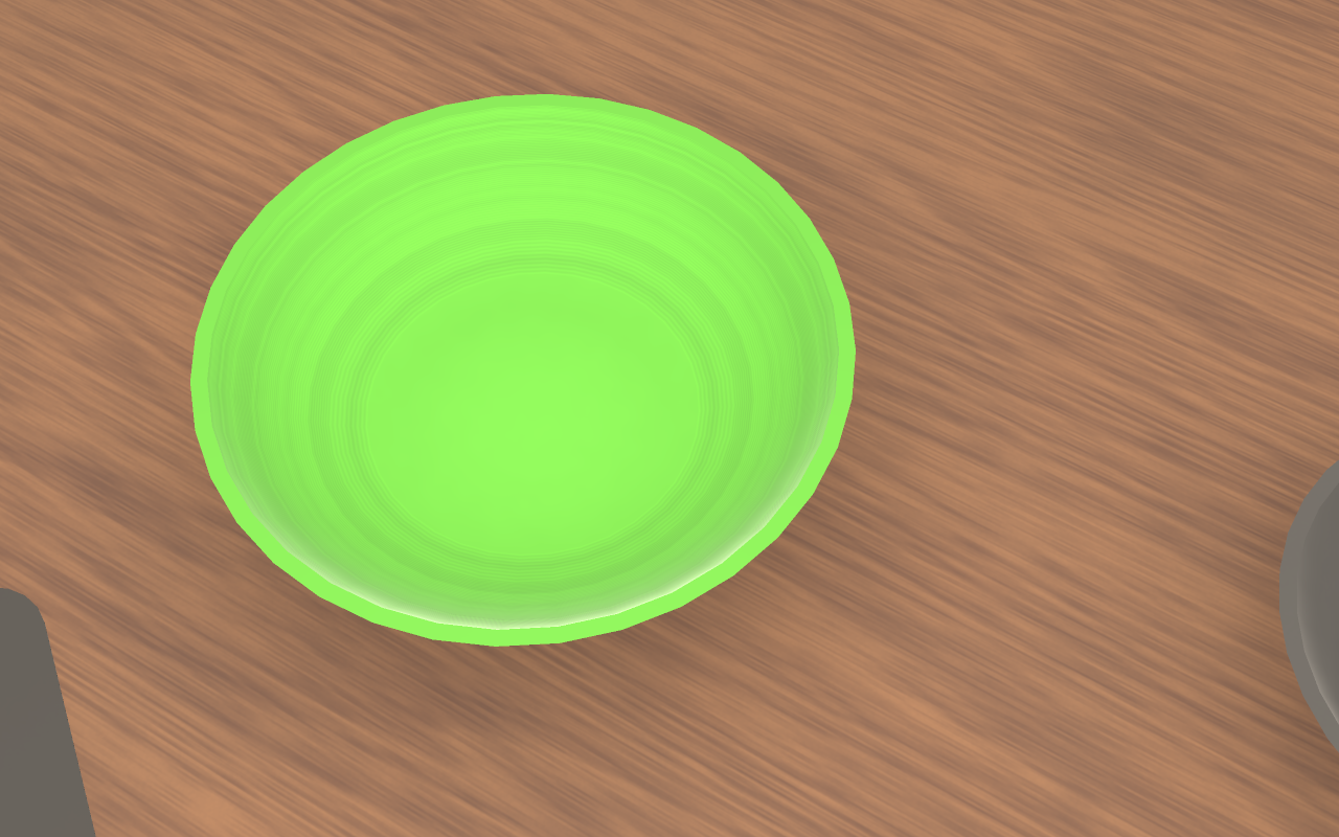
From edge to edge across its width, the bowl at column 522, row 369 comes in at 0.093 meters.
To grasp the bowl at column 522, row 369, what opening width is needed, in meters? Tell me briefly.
0.093 meters
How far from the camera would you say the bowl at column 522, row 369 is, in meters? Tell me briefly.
That's 0.259 meters.
